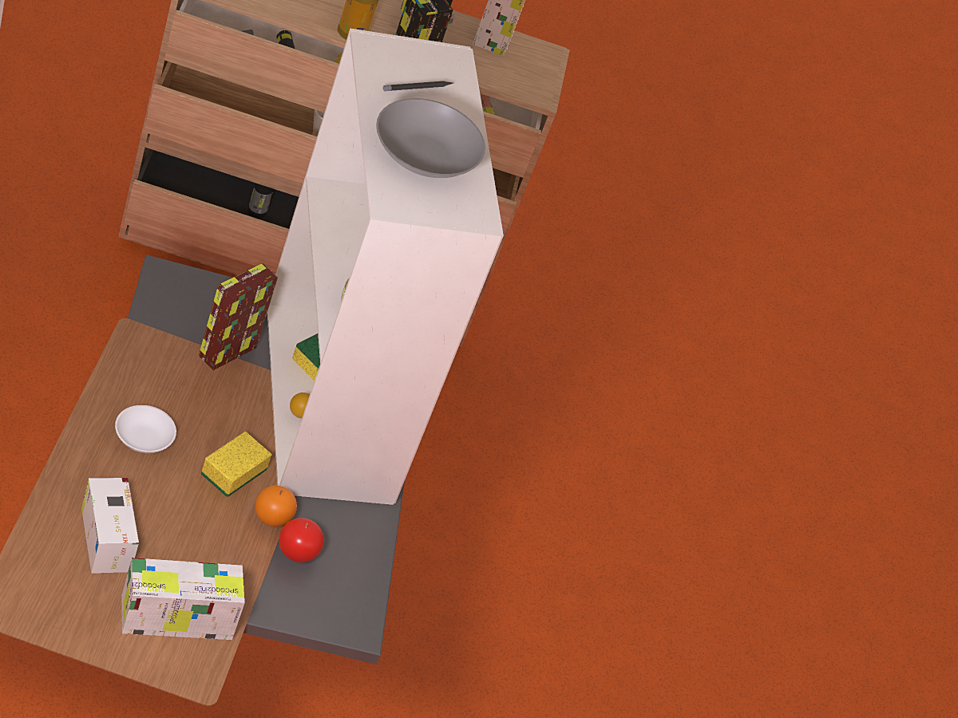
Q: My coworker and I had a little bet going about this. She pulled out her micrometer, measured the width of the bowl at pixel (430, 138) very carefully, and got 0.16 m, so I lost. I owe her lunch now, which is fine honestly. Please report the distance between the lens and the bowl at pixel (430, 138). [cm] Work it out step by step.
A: Real size ~ 16.0 cm (from the question)
Endpoints: (377, 121), (483, 156)
Apparent size = sqrt((483 - 377)**2 + (156 - 121)**2) = 112 px
Focal length ~ 2120 px
Depth = focal length * real size / apparent size = 2120 * 16.0 / 112 = 302.9 cm
